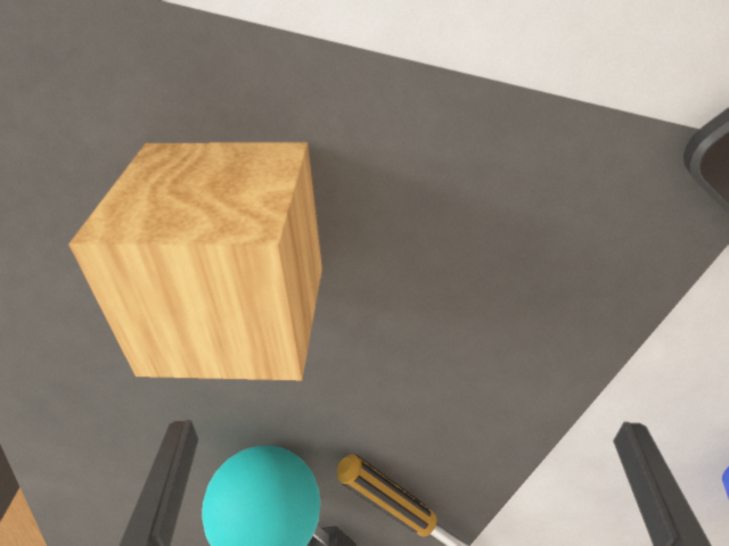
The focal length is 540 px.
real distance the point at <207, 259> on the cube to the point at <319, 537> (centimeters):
25.4
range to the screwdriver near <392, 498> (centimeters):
28.4
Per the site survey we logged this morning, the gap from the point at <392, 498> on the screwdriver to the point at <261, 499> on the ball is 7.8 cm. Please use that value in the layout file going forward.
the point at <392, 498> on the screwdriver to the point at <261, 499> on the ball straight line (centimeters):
7.8
